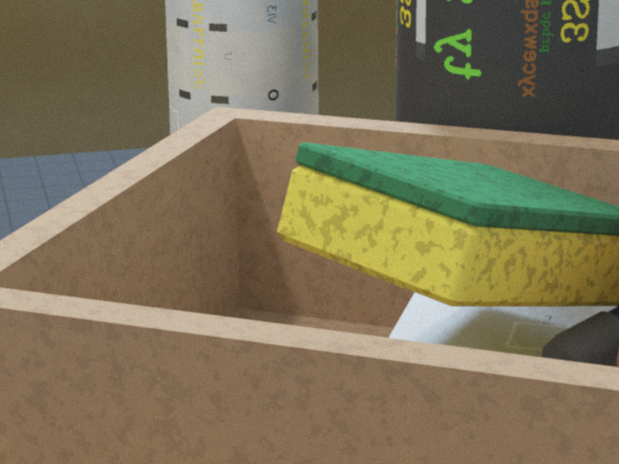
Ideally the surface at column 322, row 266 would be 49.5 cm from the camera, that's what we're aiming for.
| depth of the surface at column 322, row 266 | 58.8 cm |
